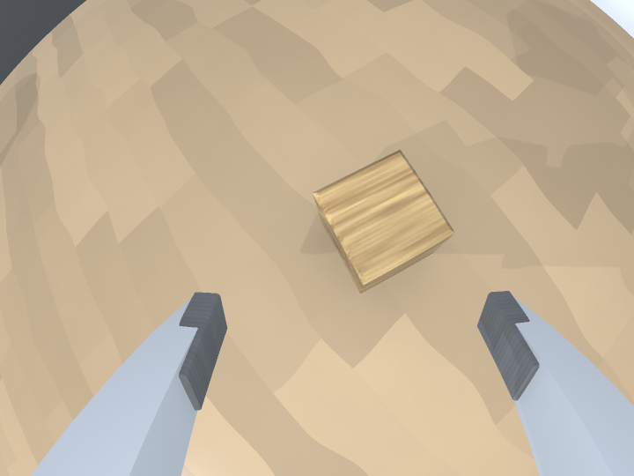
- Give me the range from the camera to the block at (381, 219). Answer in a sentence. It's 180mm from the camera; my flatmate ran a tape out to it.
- The block at (381, 219) is at a depth of 180mm.
